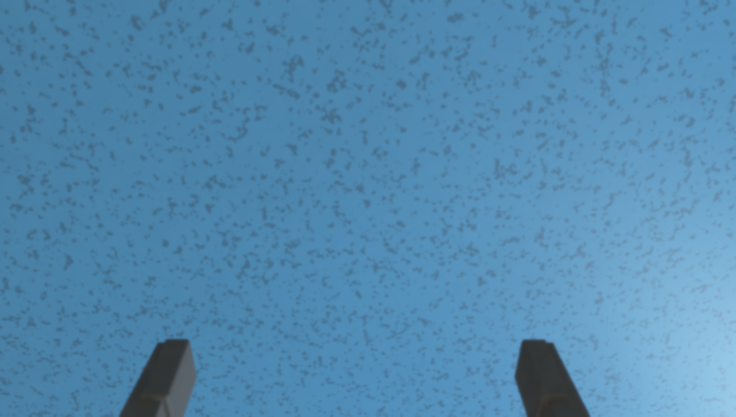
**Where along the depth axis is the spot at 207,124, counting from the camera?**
I'd say 17.5 cm.

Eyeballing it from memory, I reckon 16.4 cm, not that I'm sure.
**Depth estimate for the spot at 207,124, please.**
Depth: 17.5 cm.

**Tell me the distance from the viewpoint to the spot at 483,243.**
Maybe 20.1 cm.

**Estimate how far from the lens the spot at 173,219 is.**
Approximately 19.1 cm.

